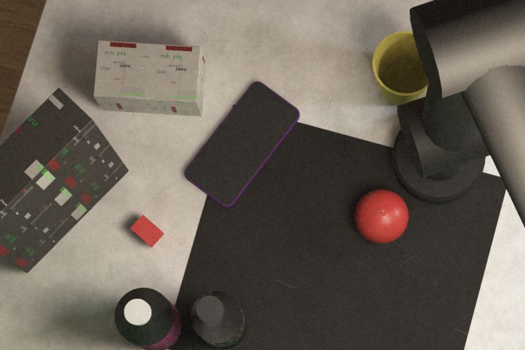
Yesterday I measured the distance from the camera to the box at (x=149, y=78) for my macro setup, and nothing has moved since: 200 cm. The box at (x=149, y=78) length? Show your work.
Depth ≈ 200.0 cm (your figure)
Endpoints: (95, 75), (203, 81)
Apparent size = √((203 − 95)² + (81 − 75)²) = 108 px
Focal length ≈ 1490 px
Real size = depth × apparent size / focal length = 200.0 × 108 / 1490 = 14.5 cm
